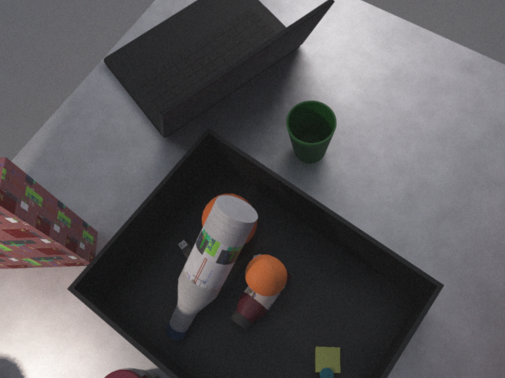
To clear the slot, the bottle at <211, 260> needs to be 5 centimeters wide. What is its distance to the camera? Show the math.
Physical span ≈ 5.8 cm
Edge pixels: (187, 260), (225, 279)
Span in pixels = √((225 - 187)² + (279 - 260)²) = 42 px
Focal length ≈ 510 px
Distance = focal length × physical span / span in pixels = 510 × 5.8 / 42 = 70.4 cm
